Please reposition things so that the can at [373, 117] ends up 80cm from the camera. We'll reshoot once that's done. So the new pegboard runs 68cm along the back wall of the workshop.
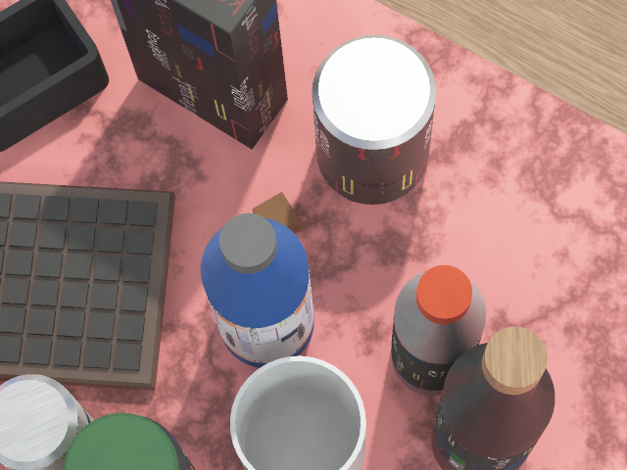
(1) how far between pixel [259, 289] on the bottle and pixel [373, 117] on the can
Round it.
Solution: 14cm.
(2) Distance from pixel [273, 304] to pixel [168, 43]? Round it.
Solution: 18cm.
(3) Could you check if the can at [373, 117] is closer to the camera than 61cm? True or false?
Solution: False.
